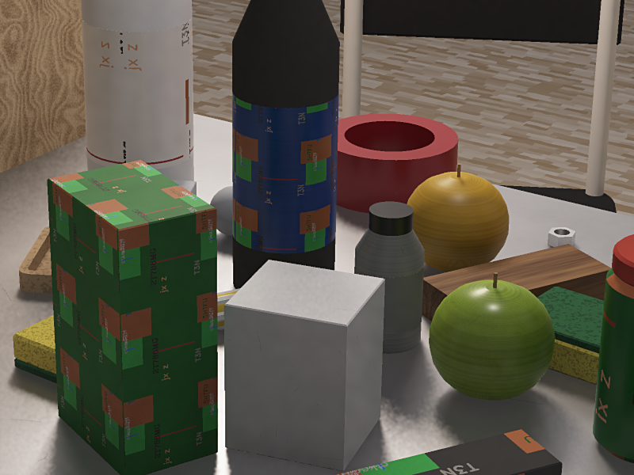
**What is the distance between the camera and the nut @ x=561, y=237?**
136.3 cm

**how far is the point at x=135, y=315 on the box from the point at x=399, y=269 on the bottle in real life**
23.7 cm

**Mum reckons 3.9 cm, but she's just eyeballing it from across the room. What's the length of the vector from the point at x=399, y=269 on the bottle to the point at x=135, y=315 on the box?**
23.7 cm

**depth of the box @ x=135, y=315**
99.9 cm

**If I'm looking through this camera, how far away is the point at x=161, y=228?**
98.8 cm

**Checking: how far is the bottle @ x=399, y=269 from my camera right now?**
117.2 cm

